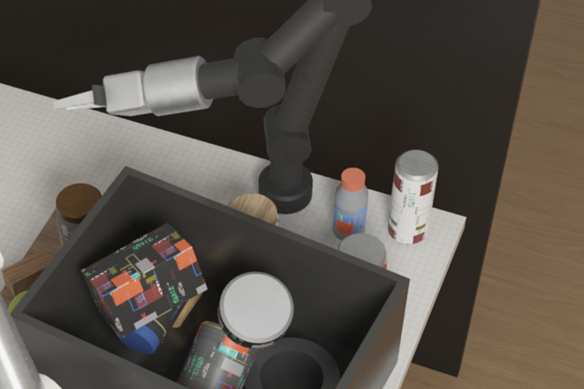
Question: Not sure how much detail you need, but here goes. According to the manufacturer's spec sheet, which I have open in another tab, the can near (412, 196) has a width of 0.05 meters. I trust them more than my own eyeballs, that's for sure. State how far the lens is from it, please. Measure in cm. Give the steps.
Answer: Actual span ≈ 5.0 cm (your figure)
Edges: (392, 194), (432, 199)
Apparent span = √((432 - 392)² + (199 - 194)²) = 40 px
Focal length ≈ 1360 px
Depth = focal length × actual span / apparent span = 1360 × 5.0 / 40 = 170.0 cm
